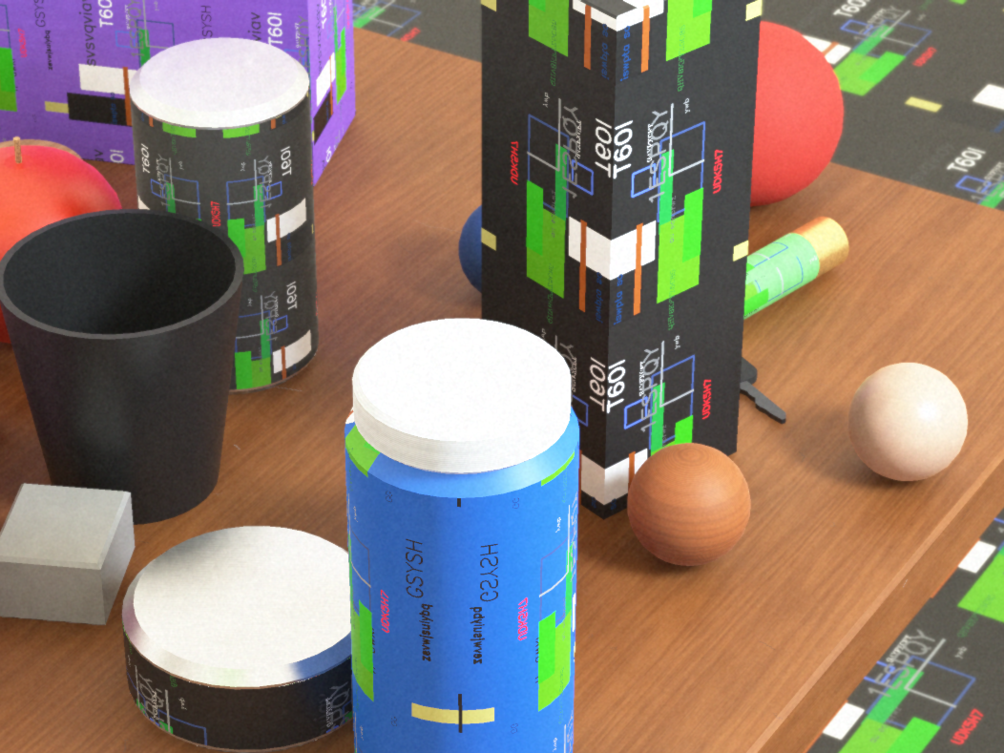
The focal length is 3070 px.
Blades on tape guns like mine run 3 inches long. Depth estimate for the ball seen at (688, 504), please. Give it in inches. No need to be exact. 41 inches
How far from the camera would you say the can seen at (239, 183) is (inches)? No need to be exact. 44 inches
